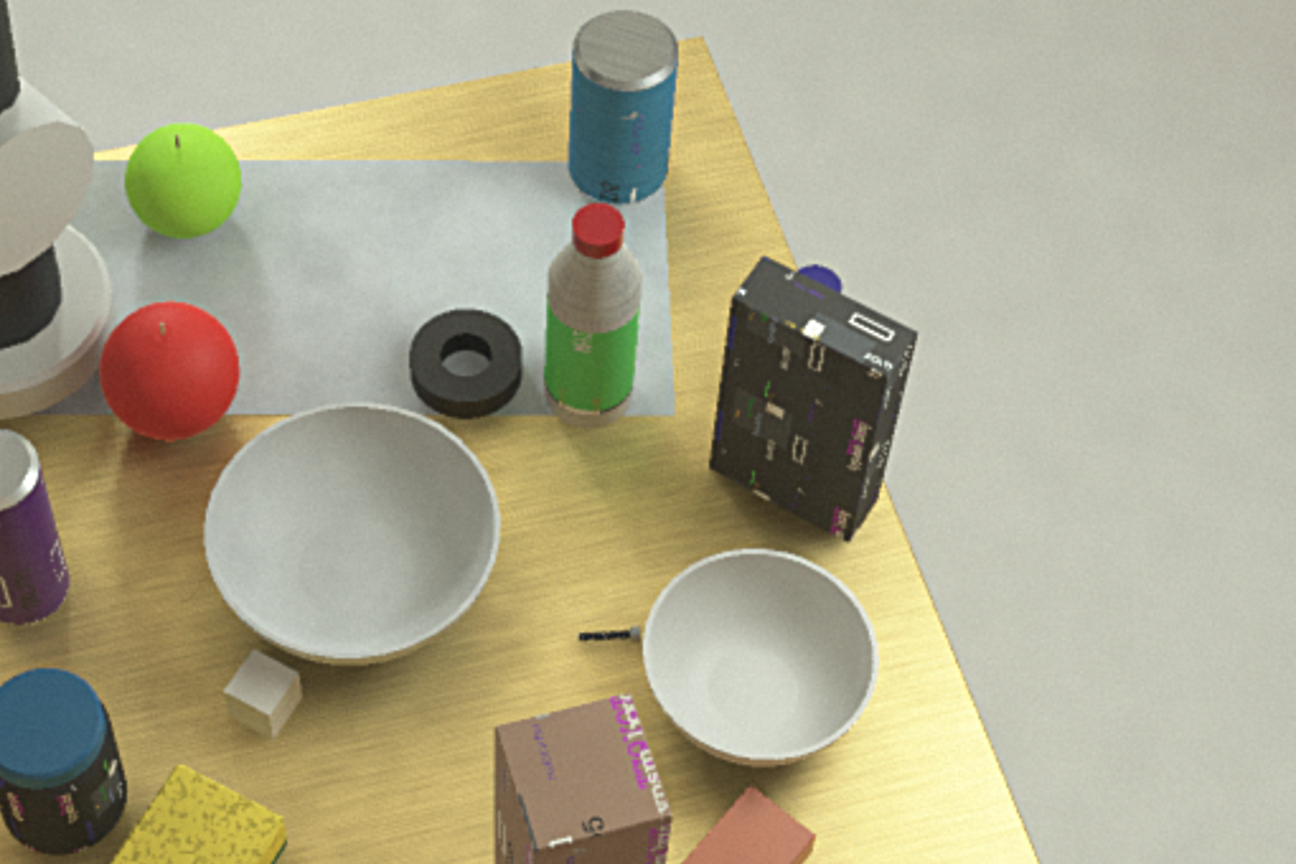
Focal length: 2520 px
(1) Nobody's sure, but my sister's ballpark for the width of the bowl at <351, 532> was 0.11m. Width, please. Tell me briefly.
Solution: I'd put it at 0.16m.
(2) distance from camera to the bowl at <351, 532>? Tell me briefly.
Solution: Close to 1.49m.
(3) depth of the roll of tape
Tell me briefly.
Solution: Around 1.53m.
